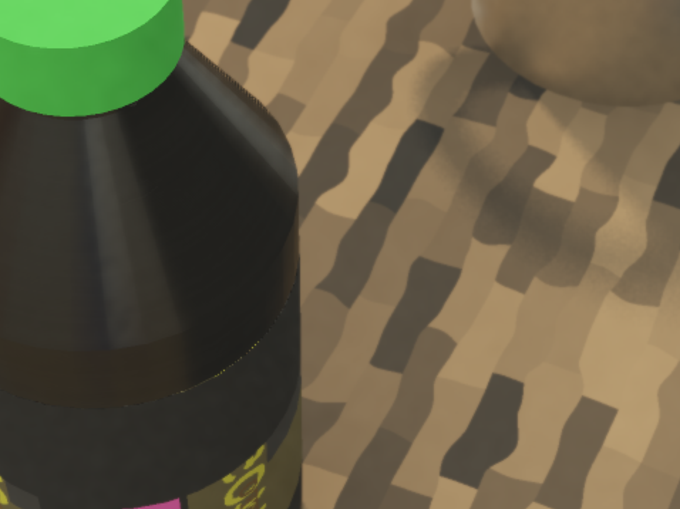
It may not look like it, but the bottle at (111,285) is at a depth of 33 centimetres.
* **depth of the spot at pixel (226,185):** 34 centimetres
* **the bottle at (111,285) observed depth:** 33 centimetres
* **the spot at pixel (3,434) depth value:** 37 centimetres
